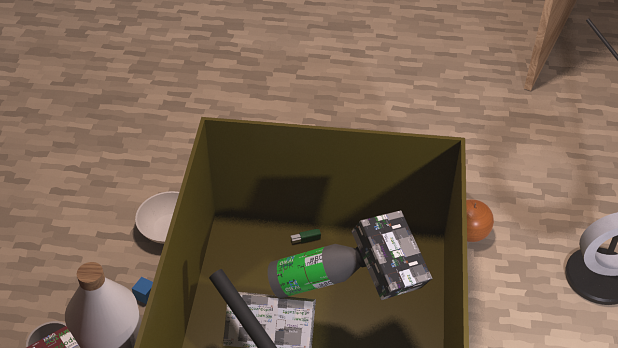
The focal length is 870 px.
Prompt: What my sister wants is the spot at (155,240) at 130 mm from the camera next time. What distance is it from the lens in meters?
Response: About 1.395 meters

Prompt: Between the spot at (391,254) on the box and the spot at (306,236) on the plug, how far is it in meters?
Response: About 0.291 meters

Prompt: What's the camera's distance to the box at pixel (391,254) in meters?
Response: About 1.154 meters

